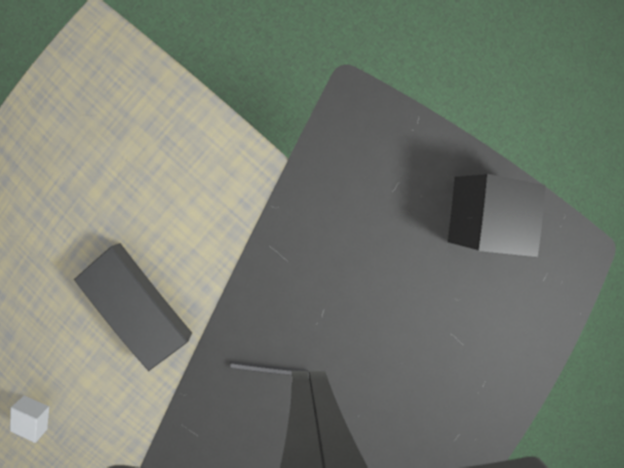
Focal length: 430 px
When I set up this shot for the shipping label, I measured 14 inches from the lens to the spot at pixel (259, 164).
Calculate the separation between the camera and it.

14 inches

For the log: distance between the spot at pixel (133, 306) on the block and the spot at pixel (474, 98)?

45.7 inches

